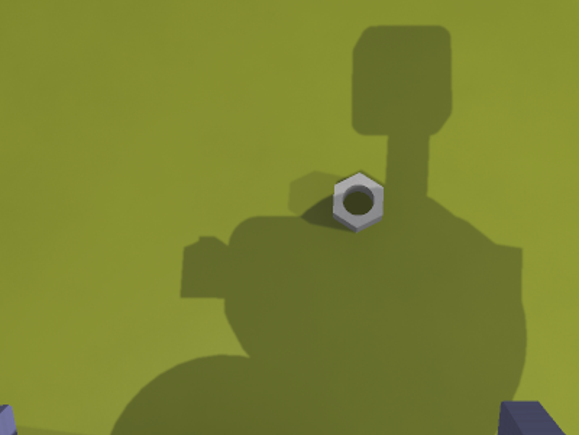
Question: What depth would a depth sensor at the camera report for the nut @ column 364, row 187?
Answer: 23.2 cm.

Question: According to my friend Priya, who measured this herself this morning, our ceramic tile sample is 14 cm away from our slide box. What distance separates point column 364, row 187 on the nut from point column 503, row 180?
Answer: 5.7 cm.

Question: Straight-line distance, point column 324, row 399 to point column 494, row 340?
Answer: 6.9 cm.

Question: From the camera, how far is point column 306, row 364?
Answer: 22.6 cm.

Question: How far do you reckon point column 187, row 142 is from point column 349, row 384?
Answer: 12 cm.

